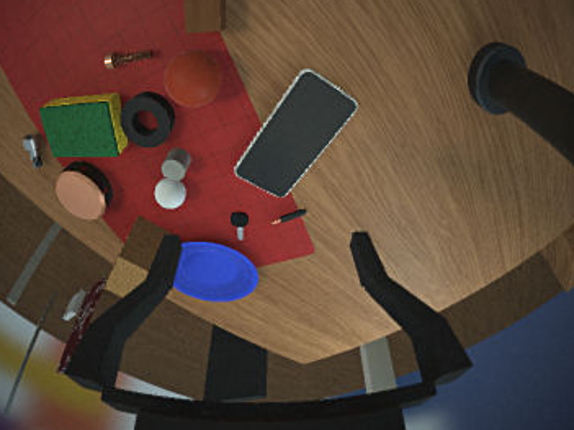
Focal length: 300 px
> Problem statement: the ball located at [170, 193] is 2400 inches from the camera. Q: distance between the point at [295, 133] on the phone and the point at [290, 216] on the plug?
4.8 inches
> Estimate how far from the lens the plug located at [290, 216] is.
15.6 inches
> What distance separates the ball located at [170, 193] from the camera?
2400 inches can't be right. It looks like about 13.1 inches.
